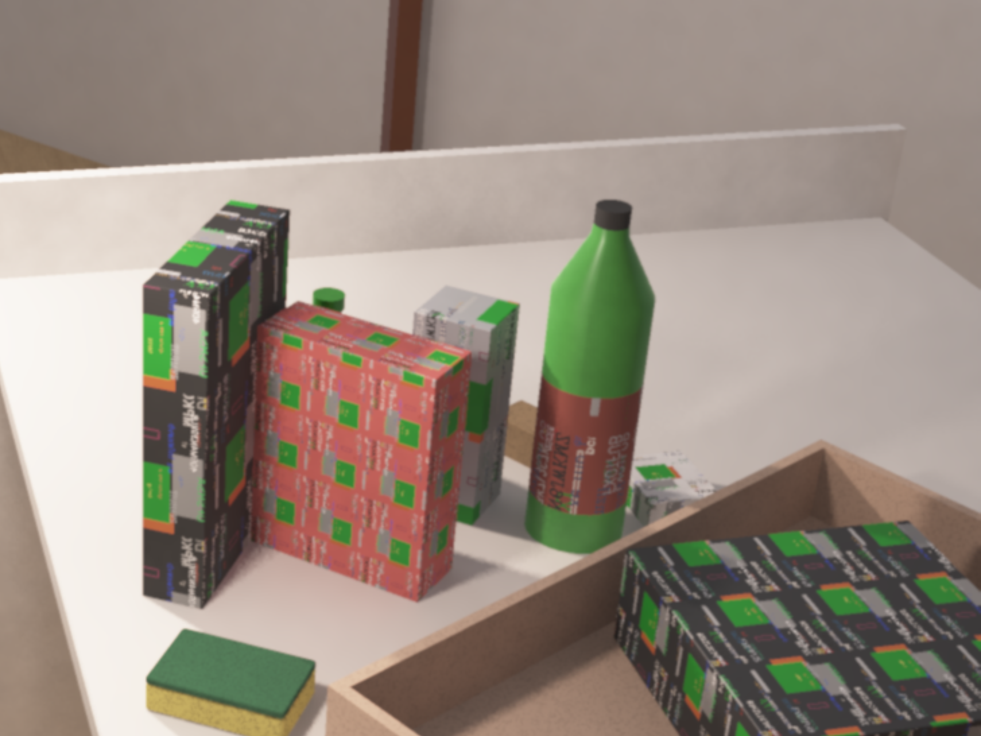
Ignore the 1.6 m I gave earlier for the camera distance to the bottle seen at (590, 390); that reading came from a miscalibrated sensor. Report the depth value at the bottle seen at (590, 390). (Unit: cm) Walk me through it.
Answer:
Physical size ≈ 31.8 cm
Endpoints: (567, 552), (616, 200)
Size in pixels = √((616 − 567)² + (552 − 200)²) = 355 px
Focal length ≈ 1870 px
Distance from the camera = focal length × physical size / size in pixels = 1870 × 31.8 / 355 = 167.5 cm
